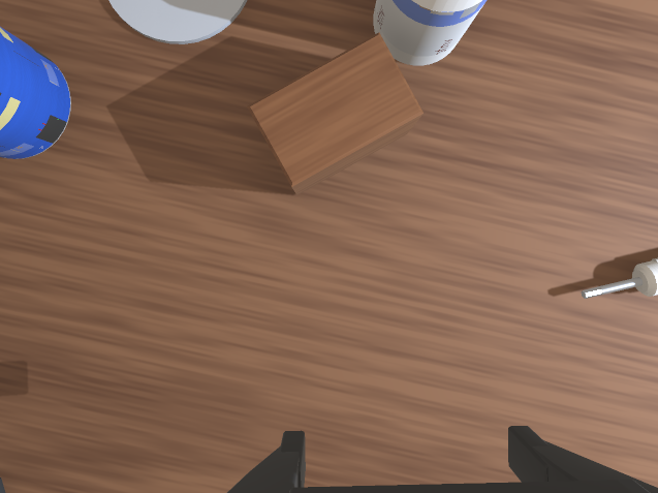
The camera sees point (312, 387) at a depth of 29 centimetres.
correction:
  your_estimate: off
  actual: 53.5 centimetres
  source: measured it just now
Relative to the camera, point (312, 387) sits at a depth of 53.5 centimetres.
